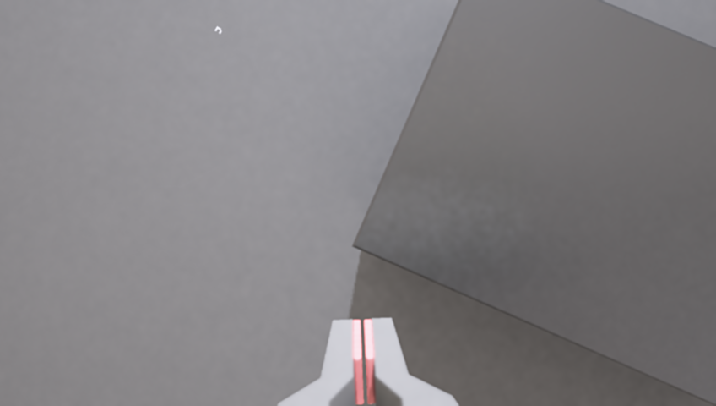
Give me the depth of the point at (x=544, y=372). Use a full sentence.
The camera sees the point at (x=544, y=372) at a depth of 21 cm.
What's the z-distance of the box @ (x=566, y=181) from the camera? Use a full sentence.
Measured from the camera, the box @ (x=566, y=181) is 14.4 cm away.
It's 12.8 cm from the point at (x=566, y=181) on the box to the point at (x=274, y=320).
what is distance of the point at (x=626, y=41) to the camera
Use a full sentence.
The point at (x=626, y=41) sits 13.8 cm from the camera.
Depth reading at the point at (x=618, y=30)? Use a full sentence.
The scene depth at the point at (x=618, y=30) is 13.8 cm.
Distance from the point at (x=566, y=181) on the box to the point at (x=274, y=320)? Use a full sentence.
The segment joining the point at (x=566, y=181) on the box and the point at (x=274, y=320) has a length of 12.8 cm.
